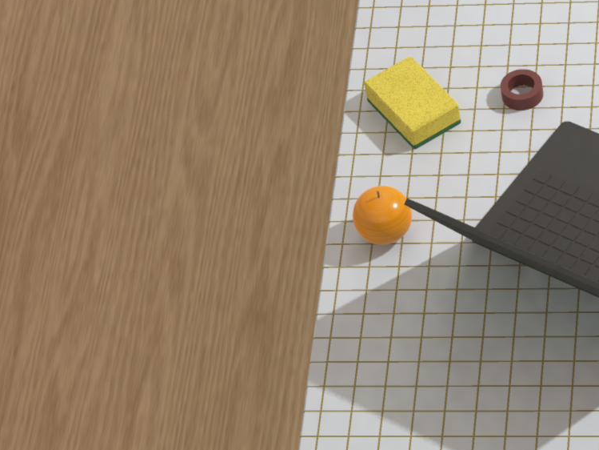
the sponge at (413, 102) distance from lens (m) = 3.91
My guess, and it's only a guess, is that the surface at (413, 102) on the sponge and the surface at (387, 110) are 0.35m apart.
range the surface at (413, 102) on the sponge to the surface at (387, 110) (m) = 0.03
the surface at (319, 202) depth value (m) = 4.98
